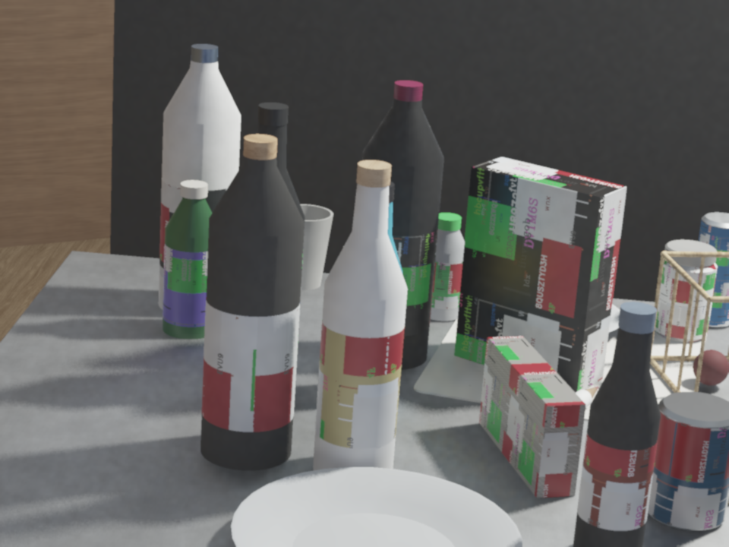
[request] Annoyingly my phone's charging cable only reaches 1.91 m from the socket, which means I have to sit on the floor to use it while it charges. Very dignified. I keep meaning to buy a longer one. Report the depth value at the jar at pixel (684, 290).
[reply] roughly 1.91 m
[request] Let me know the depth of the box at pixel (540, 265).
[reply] roughly 1.76 m
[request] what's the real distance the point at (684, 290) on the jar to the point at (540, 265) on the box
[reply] roughly 0.25 m
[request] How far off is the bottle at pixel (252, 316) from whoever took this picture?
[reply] roughly 1.49 m
